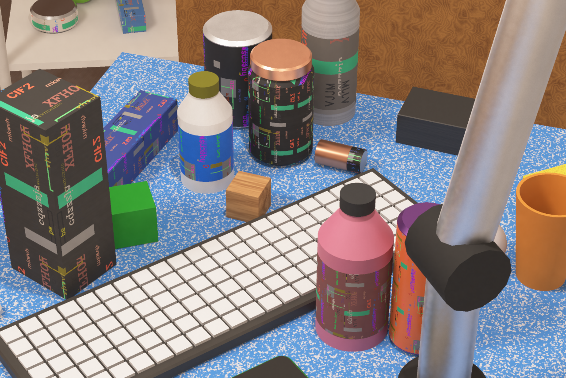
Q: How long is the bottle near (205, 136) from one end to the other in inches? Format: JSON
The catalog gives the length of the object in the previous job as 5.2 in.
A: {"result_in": 5}
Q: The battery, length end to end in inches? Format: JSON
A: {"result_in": 2.1}
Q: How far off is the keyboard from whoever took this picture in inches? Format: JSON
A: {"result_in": 45.6}
